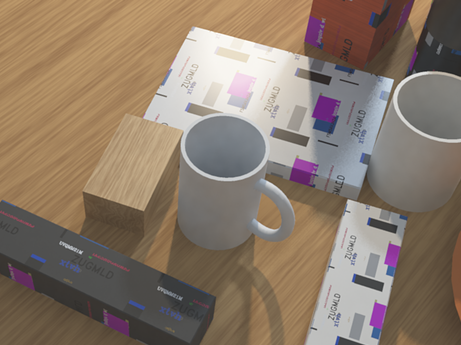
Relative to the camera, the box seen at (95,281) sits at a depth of 570 mm.
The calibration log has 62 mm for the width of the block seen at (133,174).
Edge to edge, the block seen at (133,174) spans 62 mm.
